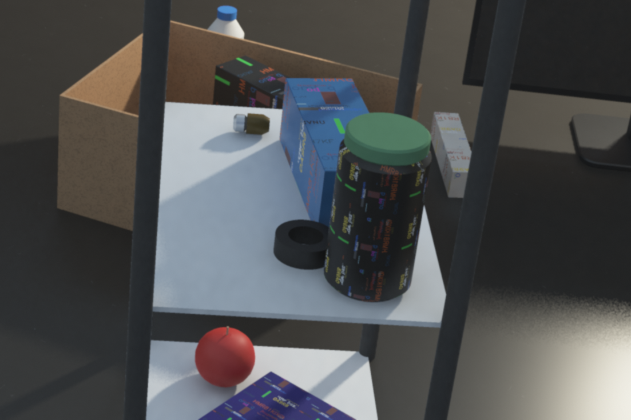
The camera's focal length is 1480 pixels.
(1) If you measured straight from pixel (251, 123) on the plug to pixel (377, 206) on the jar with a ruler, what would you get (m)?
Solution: 0.32 meters.
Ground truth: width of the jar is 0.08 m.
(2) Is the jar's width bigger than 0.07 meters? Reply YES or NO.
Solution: YES.
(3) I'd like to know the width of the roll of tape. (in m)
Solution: 0.05 meters.
